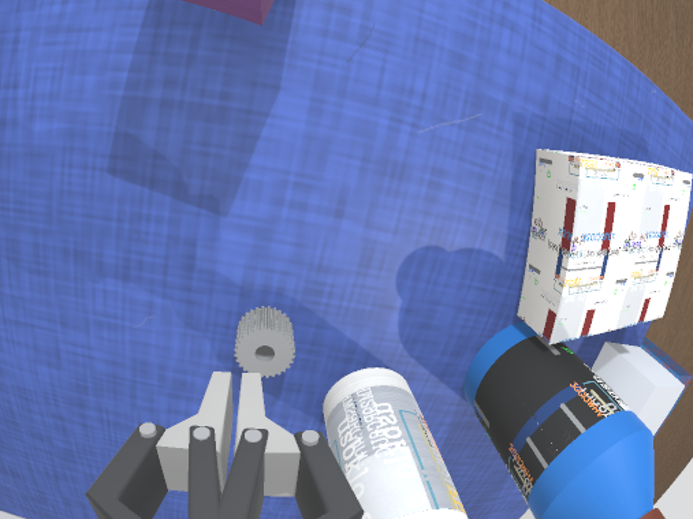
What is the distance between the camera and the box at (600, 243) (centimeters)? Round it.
It's 15 centimetres away.

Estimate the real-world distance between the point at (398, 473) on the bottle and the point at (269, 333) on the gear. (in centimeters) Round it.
Looks like 8 centimetres.

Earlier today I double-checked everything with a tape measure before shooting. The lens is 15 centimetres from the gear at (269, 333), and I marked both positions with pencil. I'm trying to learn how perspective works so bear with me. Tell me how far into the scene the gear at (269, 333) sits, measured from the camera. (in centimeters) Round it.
It's 15 centimetres, as stated.

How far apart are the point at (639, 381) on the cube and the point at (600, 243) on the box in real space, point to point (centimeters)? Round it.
I get 11 centimetres.

